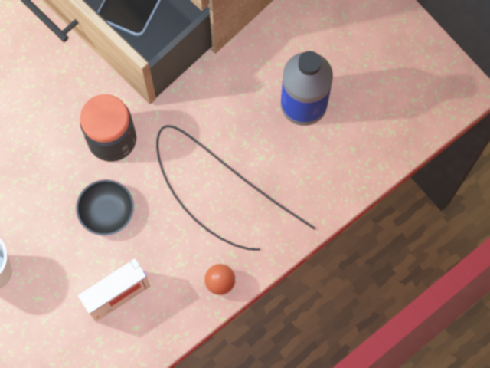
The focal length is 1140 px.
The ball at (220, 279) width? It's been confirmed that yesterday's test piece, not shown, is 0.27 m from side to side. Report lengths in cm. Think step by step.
Depth ≈ 154.8 cm
Edge pixels: (204, 279), (235, 279)
Apparent size = 235 - 204 = 31 px
Actual size = depth × apparent size / focal length = 154.8 × 31 / 1140 = 4.2 cm
